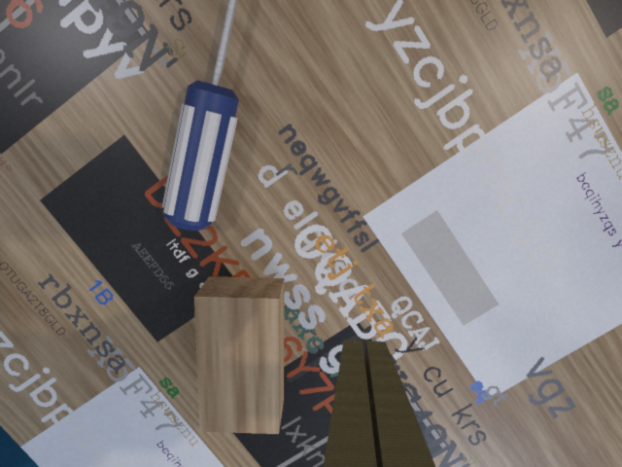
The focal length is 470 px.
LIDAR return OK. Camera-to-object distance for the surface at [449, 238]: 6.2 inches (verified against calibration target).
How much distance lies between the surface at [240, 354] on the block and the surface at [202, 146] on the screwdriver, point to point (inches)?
2.6 inches
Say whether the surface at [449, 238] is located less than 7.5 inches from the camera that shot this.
yes
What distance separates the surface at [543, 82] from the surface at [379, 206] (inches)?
2.5 inches
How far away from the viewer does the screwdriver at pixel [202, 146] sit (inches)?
5.4 inches
